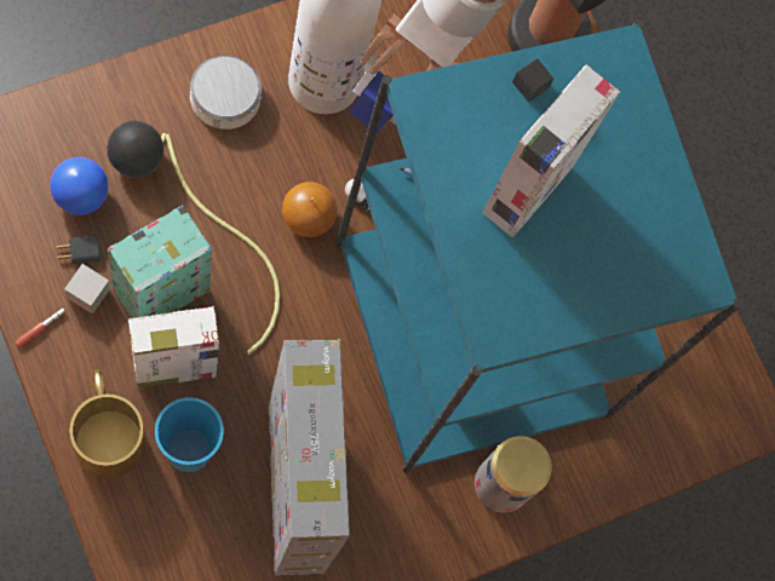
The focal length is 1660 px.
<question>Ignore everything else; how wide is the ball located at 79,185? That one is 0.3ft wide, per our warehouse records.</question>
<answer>According to the information above, 0.3ft.</answer>
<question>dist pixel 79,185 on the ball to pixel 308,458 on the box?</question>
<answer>I get 2.2ft.</answer>
